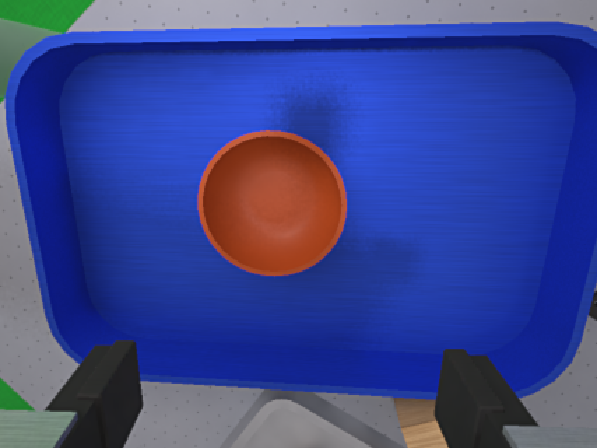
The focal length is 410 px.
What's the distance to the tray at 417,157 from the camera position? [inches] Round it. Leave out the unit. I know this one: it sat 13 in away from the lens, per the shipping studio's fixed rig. 13
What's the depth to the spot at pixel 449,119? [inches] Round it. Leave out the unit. 13
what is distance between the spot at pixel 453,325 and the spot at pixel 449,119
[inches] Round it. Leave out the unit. 7
